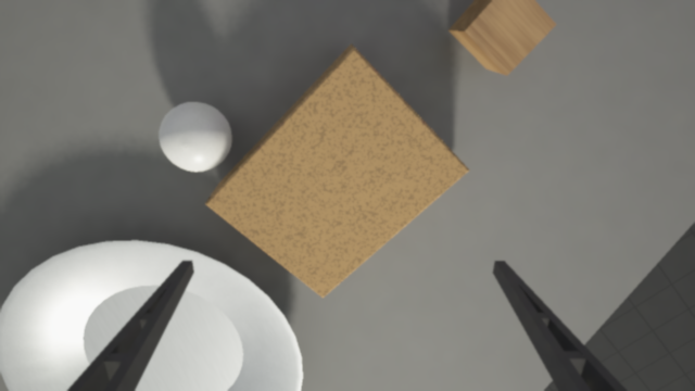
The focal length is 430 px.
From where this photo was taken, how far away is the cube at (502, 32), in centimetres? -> 15.5 cm.
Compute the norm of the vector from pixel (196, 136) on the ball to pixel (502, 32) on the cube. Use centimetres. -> 11.8 cm.
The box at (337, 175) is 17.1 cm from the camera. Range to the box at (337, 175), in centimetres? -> 17.1 cm.
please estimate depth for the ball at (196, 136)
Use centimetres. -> 16.2 cm.
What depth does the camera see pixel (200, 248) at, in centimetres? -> 21 cm.
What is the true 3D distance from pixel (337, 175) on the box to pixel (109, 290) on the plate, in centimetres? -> 13.1 cm.
